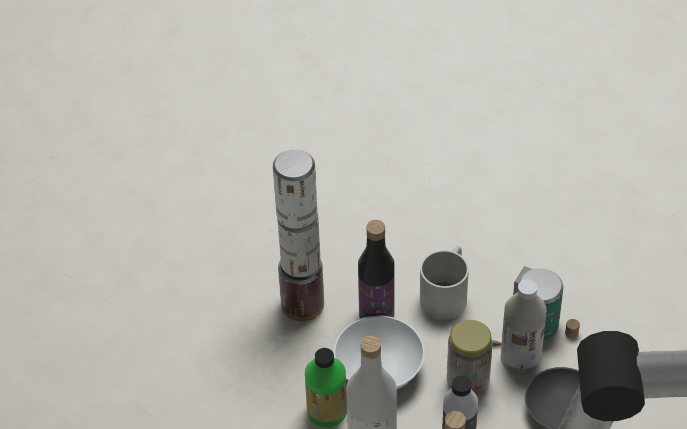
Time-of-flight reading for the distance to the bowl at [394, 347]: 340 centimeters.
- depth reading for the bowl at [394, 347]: 340 centimeters
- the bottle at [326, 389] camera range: 320 centimeters
